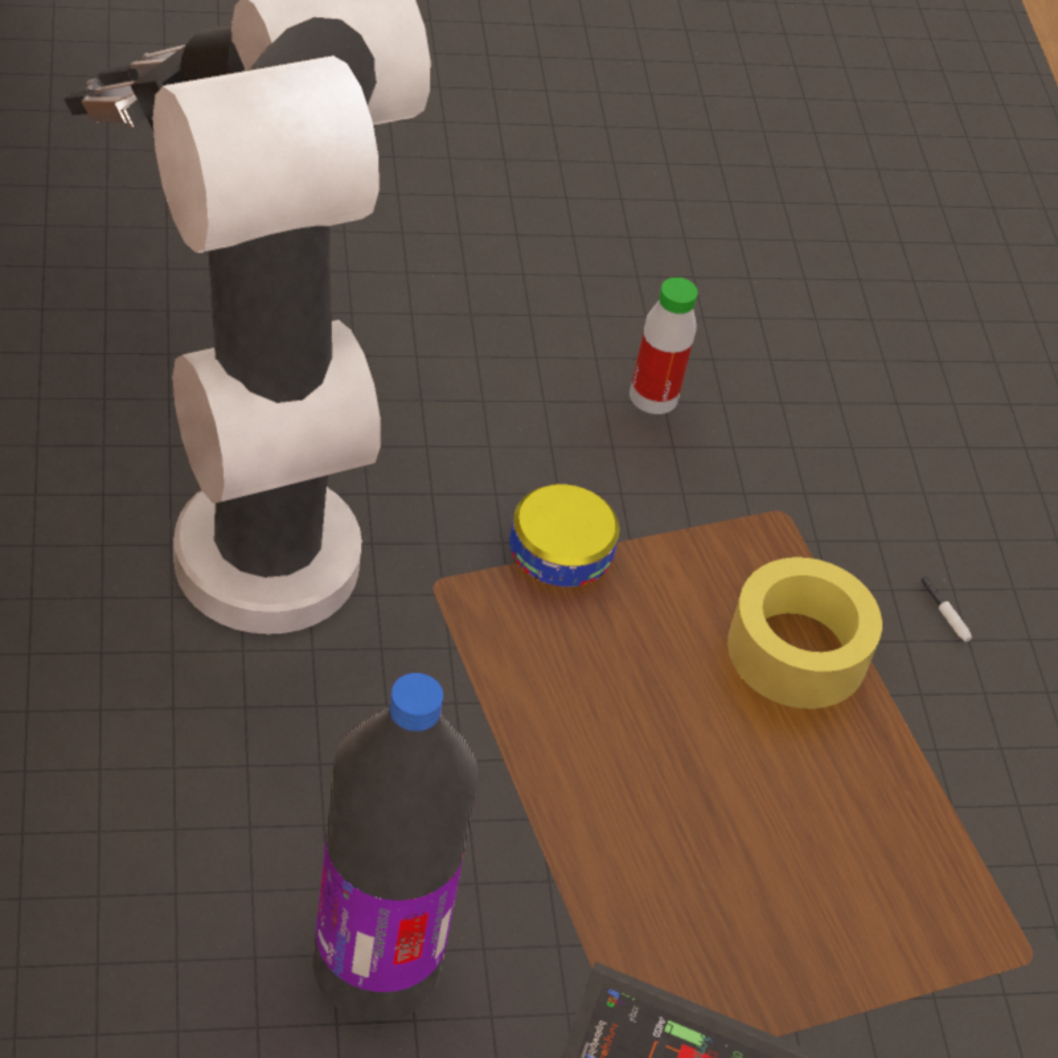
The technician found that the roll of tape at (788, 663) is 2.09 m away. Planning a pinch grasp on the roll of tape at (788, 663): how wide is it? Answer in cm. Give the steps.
Distance from the camera ≈ 209.0 cm (from the question)
Endpoints: (735, 610), (872, 655)
Apparent size = √((872 − 735)² + (655 − 610)²) = 144 px
Focal length ≈ 2220 px
Actual size = distance from the camera × apparent size / focal length = 209.0 × 144 / 2220 = 13.6 cm
